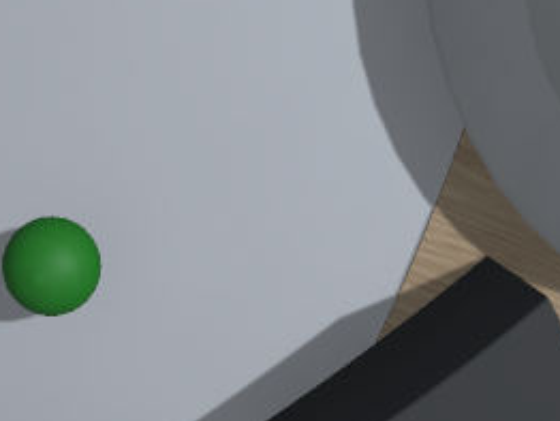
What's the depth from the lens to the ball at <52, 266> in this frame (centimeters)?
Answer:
21.6 centimetres from the camera.
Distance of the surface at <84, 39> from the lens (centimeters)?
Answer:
Approximately 24.2 centimetres.
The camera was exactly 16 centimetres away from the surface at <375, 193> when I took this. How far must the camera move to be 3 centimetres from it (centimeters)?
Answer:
That comes to 13 centimetres.
